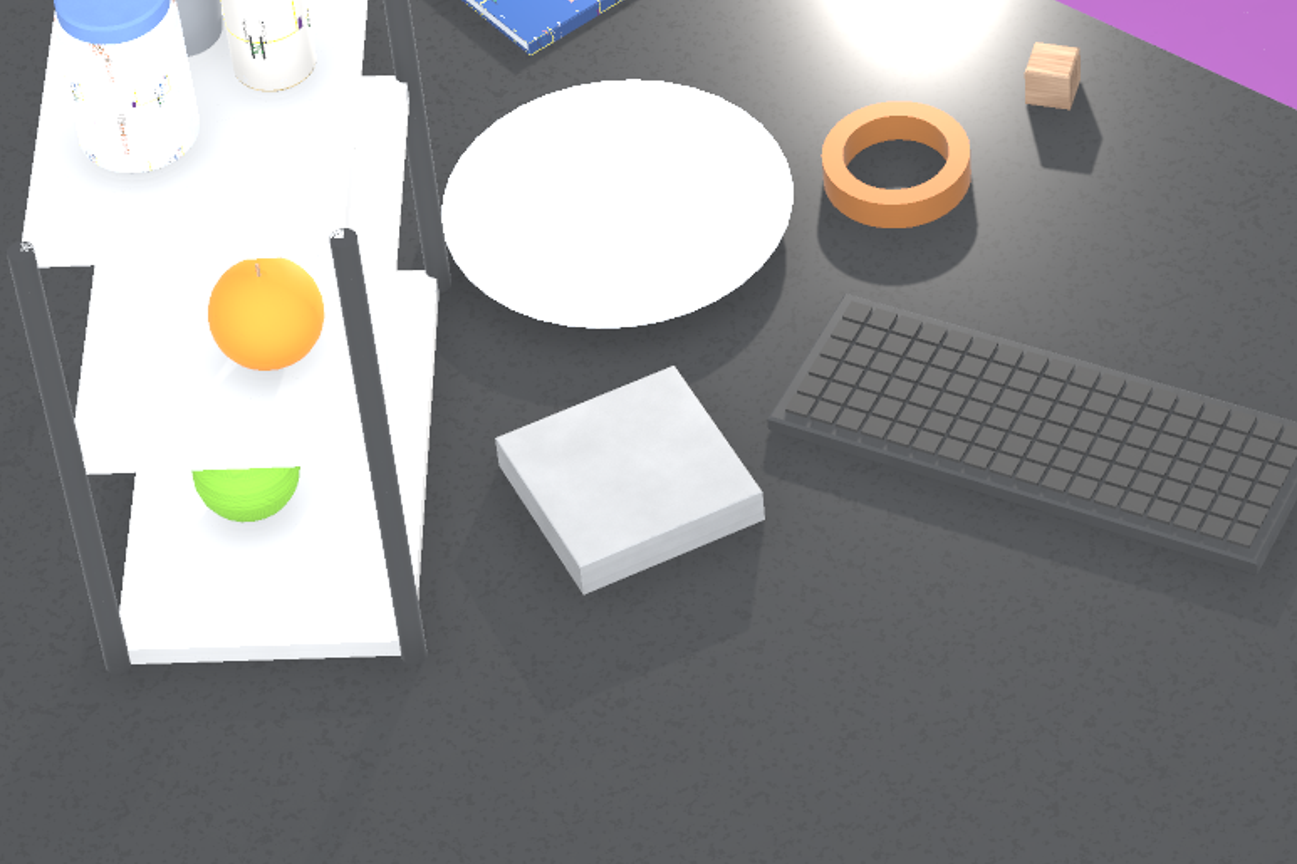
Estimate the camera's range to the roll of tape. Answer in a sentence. Measured from the camera, the roll of tape is 3.66 m away.
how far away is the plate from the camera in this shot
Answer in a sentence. The range from the camera to the plate is 3.72 m.
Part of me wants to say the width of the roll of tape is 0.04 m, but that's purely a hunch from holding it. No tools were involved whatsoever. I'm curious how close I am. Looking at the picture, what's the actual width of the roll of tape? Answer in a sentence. Edge to edge, the roll of tape spans 0.11 m.
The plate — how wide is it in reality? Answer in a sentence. In reality, the plate is 0.25 m wide.
